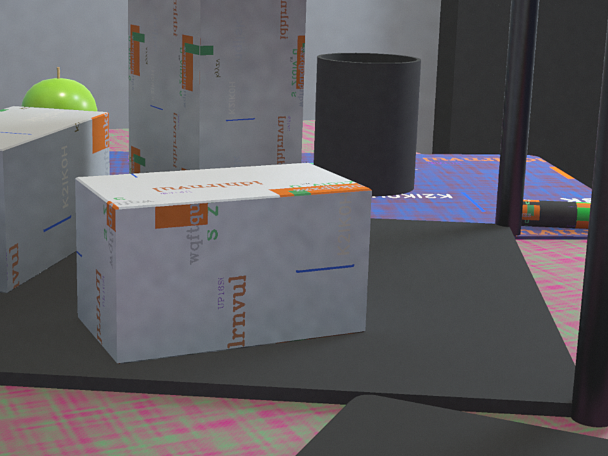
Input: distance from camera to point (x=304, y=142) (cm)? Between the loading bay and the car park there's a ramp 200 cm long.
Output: Somewhere near 110.8 cm.
